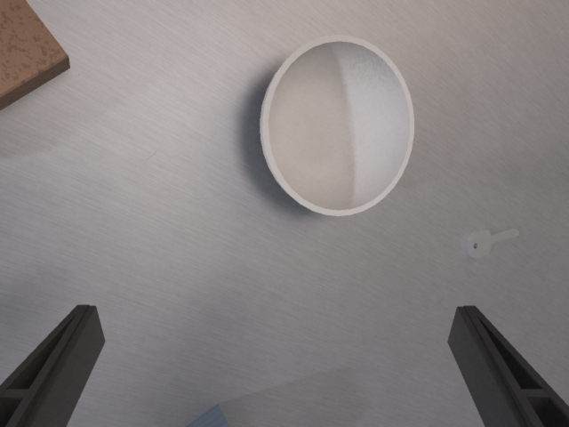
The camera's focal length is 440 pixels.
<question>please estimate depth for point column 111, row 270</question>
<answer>The camera is 8.3 inches from point column 111, row 270.</answer>
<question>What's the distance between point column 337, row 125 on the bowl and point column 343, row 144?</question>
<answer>I'd say 0.4 inches.</answer>
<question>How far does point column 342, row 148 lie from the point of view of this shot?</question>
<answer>Depth: 9.9 inches.</answer>
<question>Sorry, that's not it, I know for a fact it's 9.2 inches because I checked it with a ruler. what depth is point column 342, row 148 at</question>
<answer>The answer is 9.2 inches.</answer>
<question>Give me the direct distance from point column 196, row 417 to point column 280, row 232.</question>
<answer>It comes to 4.1 inches.</answer>
